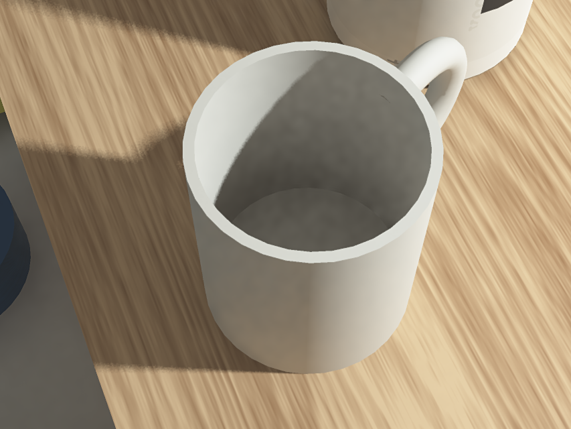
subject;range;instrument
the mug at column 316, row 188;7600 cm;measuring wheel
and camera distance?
I think there's been a mix-up: it looks like 34.2 cm, not 7600 cm.

